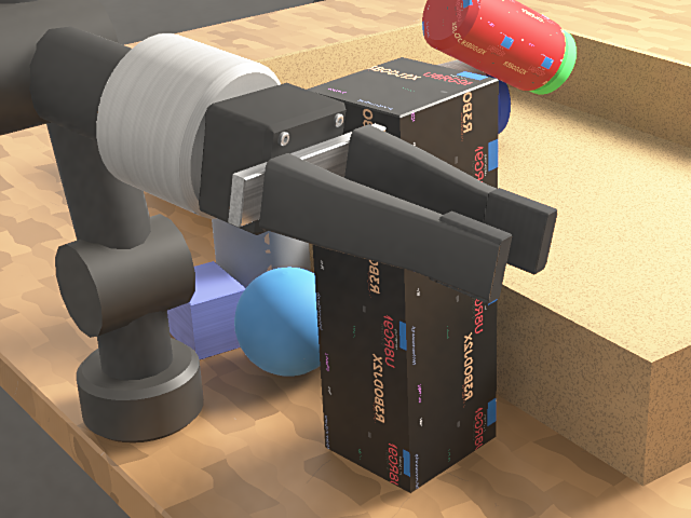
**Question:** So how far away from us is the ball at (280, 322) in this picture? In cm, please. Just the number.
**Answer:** 73

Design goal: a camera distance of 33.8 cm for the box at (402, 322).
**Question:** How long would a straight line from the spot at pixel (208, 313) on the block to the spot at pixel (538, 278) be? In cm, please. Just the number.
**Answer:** 23.8

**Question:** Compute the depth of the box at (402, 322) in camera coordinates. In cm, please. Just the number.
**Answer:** 61.1

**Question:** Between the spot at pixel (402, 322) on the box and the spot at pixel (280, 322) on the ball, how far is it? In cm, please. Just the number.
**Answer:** 13.6

